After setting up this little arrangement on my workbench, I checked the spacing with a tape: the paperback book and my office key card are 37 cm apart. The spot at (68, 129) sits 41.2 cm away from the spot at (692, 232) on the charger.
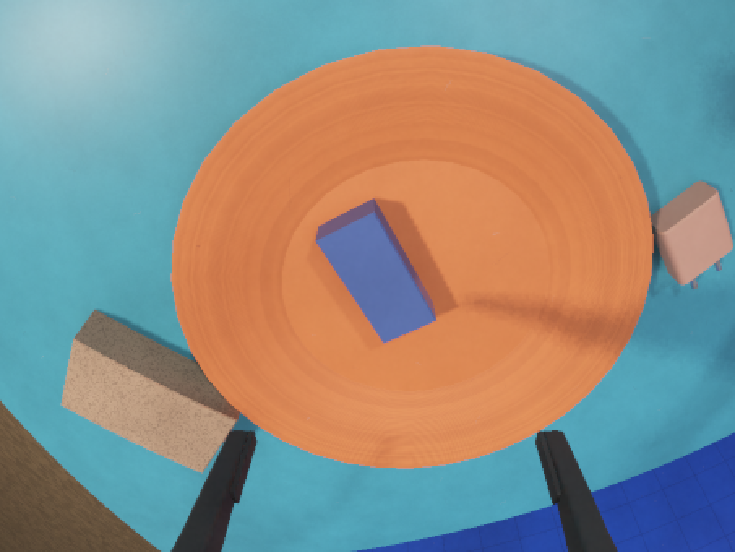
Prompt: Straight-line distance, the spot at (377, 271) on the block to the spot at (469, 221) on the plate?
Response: 6.5 cm.

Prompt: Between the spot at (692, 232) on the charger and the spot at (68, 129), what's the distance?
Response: 41.2 cm.

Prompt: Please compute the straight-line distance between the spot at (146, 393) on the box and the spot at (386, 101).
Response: 25.8 cm.

